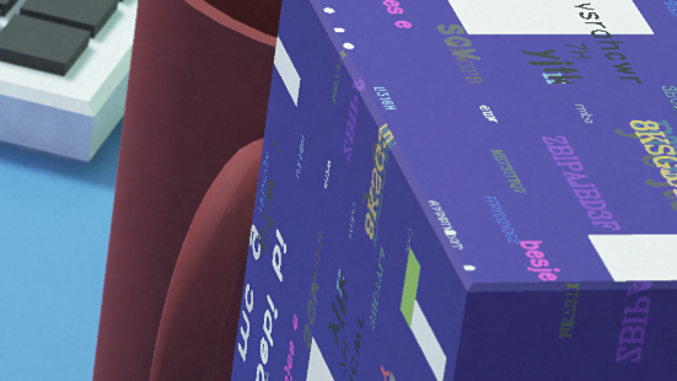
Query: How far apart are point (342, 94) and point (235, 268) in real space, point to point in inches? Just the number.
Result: 5
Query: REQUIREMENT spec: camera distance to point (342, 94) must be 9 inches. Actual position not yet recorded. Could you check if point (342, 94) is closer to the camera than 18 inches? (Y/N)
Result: N.
